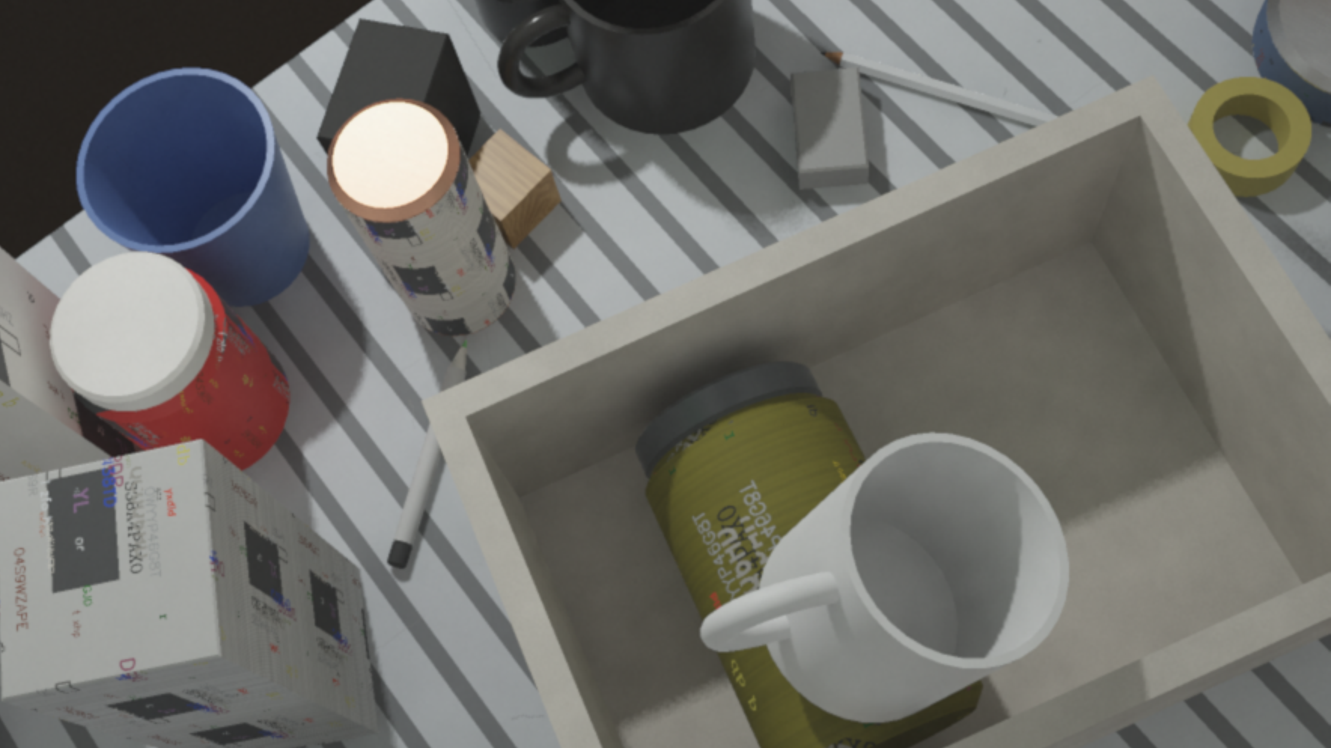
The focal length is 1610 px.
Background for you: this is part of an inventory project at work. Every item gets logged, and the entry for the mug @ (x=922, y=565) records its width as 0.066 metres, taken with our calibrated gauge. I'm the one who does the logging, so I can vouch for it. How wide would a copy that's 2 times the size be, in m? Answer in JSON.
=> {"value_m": 0.132}
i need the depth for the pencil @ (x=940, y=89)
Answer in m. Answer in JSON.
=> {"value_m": 0.679}
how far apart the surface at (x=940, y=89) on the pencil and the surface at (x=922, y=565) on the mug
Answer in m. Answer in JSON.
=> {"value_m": 0.23}
